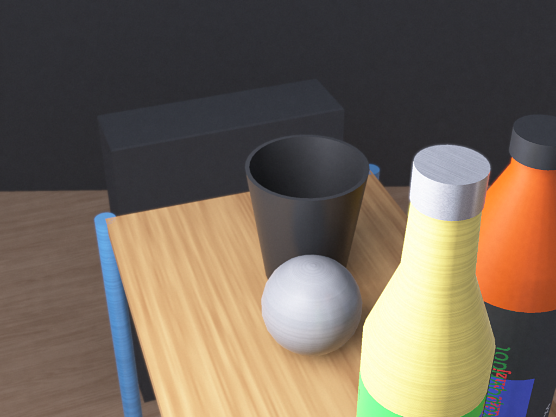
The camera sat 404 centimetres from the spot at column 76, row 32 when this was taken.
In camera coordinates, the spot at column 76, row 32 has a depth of 404 centimetres.
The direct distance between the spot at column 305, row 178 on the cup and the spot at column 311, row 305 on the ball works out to 18.6 centimetres.
